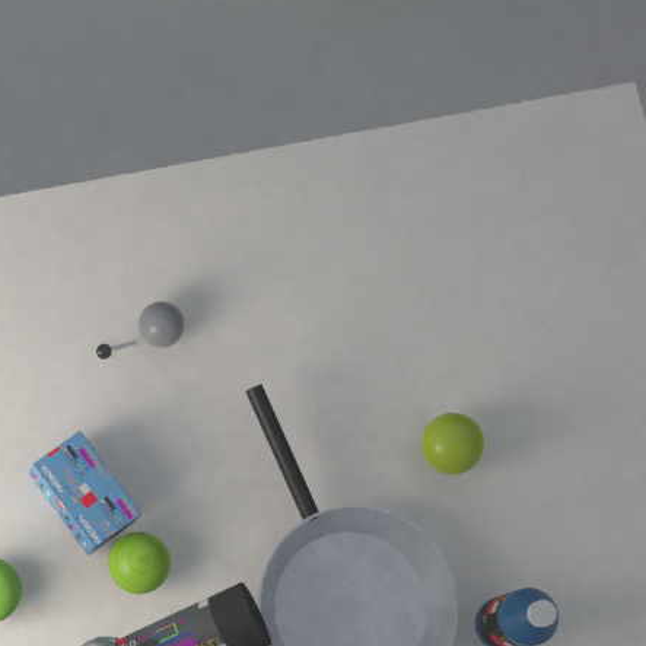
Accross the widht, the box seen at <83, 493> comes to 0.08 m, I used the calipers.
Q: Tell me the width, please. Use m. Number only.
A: 0.08
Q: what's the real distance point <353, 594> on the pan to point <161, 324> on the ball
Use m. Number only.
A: 0.42
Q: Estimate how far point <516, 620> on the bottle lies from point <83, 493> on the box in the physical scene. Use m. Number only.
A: 0.54
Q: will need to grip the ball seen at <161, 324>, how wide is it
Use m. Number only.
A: 0.06
